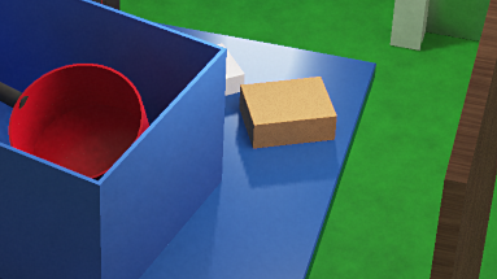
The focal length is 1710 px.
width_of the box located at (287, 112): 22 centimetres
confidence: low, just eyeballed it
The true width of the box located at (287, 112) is 12 centimetres.
